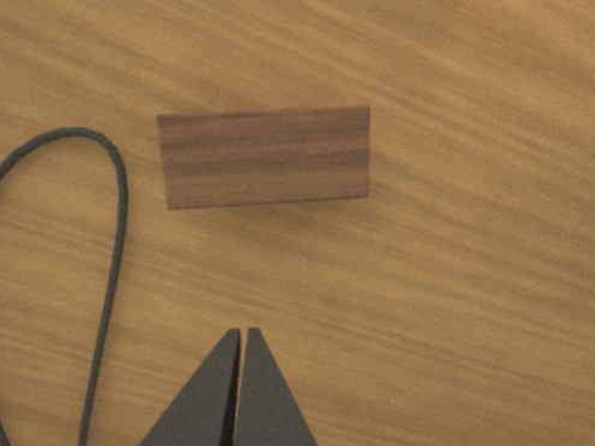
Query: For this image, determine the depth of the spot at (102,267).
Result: 19.5 centimetres
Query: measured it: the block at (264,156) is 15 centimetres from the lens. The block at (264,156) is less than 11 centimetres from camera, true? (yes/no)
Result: no
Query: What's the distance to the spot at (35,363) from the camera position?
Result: 20.8 centimetres
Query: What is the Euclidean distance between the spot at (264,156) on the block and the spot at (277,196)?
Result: 1.7 centimetres
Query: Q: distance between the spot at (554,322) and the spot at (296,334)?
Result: 15 centimetres
